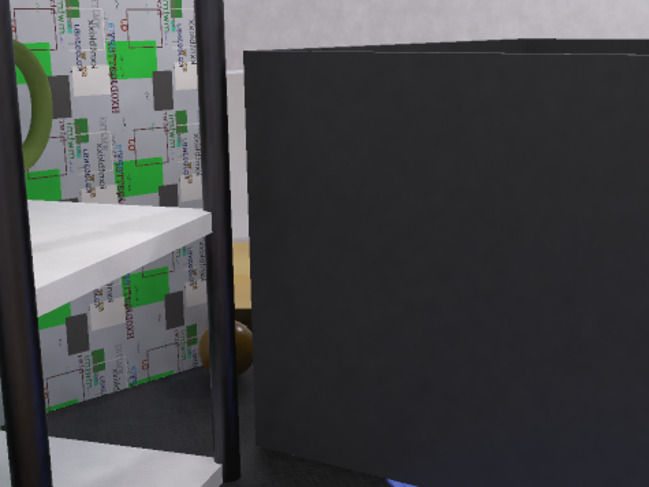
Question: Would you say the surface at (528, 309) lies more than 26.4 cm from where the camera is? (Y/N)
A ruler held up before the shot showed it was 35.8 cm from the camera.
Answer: Y

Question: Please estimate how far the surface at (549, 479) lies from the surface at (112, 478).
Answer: 17.5 cm

